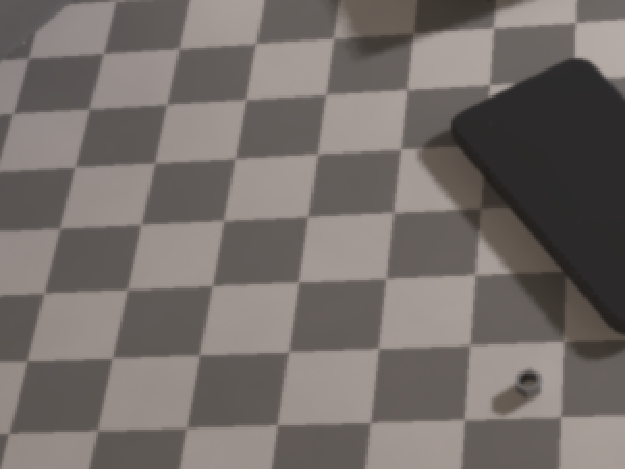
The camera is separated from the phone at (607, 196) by 869mm.
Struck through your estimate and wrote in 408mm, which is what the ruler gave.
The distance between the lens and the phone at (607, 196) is 408mm.
